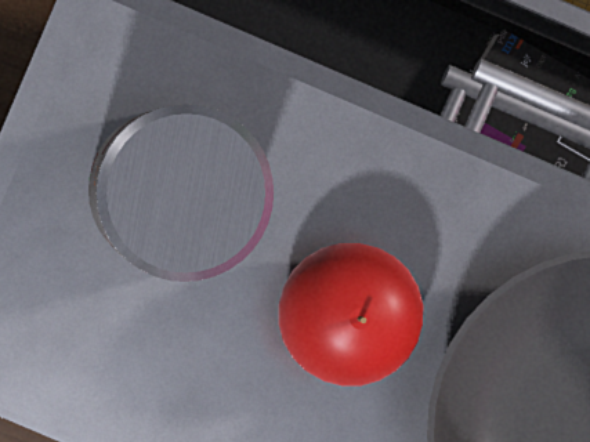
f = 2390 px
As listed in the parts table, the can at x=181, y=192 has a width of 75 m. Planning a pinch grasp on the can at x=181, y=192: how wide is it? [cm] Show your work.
75 m can't be right, so I'll go by the picture.
Depth ≈ 99.6 cm
Edge pixels: (118, 127), (246, 255)
Apparent size = sqrt((246 - 118)^2 + (255 - 127)^2) = 181 px
Physical size = depth * apparent size / focal length = 99.6 * 181 / 2390 = 7.5 cm
